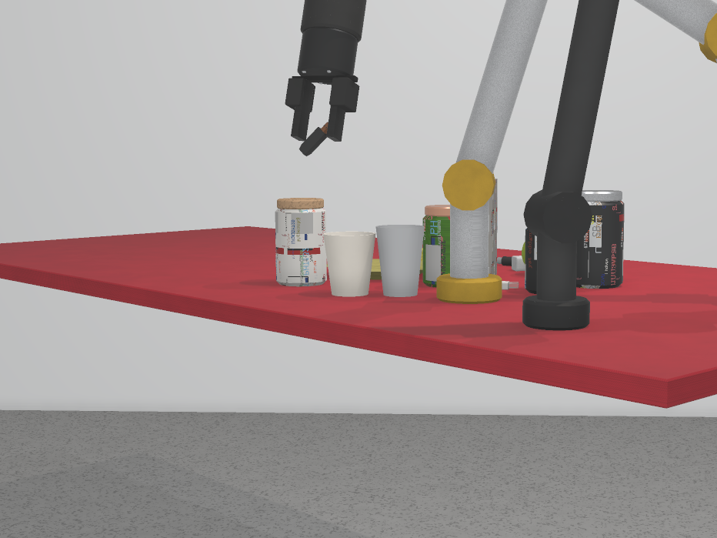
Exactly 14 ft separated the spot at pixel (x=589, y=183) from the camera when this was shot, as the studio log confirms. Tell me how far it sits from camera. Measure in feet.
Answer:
The z-distance from the camera to the spot at pixel (x=589, y=183) is 14 ft.
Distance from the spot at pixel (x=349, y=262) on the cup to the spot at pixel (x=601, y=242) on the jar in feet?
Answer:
Measured point to point, the spot at pixel (x=601, y=242) on the jar and the spot at pixel (x=349, y=262) on the cup are 1.3 ft apart.
